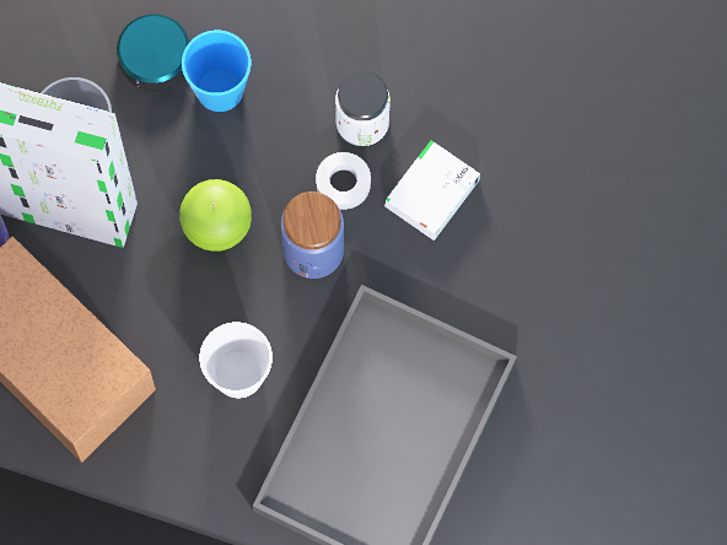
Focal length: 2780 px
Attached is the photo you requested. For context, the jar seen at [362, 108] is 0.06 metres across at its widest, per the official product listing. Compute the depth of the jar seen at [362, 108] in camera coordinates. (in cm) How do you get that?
Physical size = 6.0 cm (your figure)
Edge pixels: (337, 108), (388, 108)
Size in pixels = 388 - 337 = 51 px
Depth = focal length * physical size / size in pixels = 2780 * 6.0 / 51 = 327.1 cm
